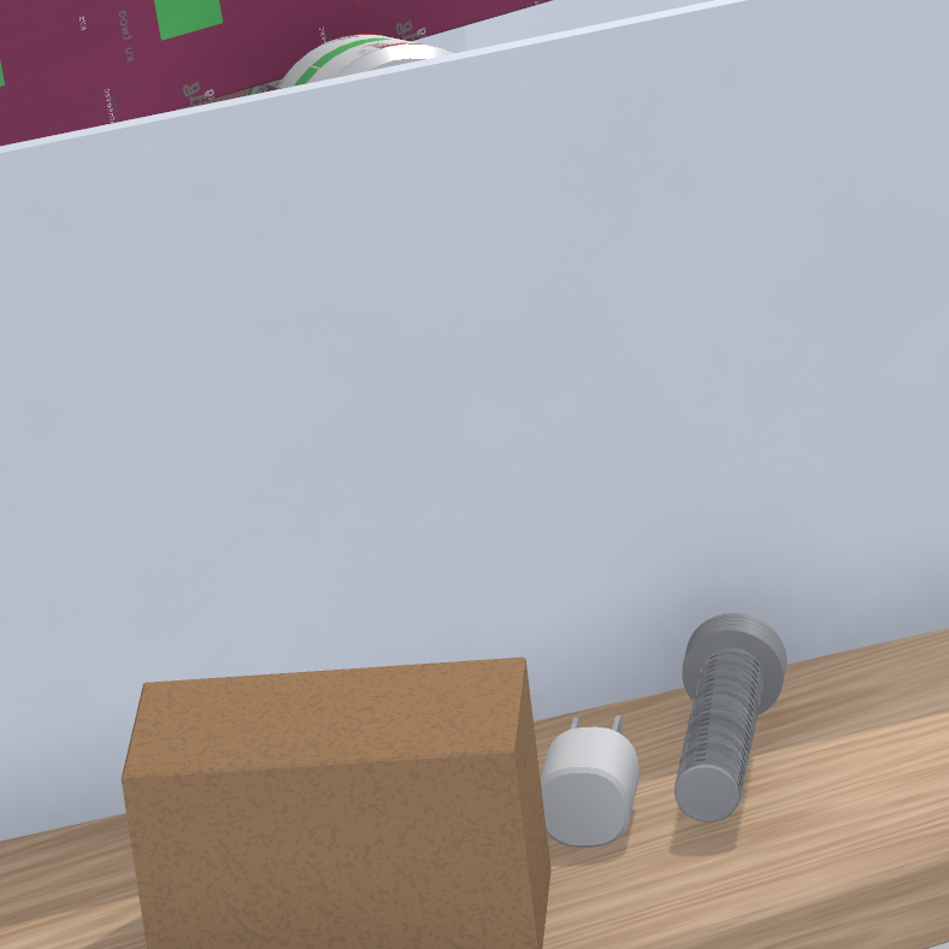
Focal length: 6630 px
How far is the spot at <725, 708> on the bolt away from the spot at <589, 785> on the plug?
Around 0.05 meters
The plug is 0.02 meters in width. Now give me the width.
0.02 meters
